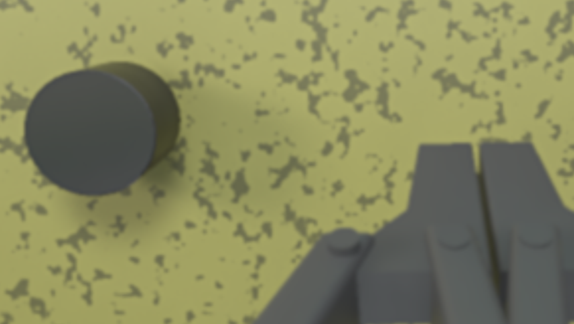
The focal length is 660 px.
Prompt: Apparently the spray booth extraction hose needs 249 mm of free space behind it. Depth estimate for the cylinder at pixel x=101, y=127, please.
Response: 183 mm

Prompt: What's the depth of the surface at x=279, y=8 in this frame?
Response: 191 mm

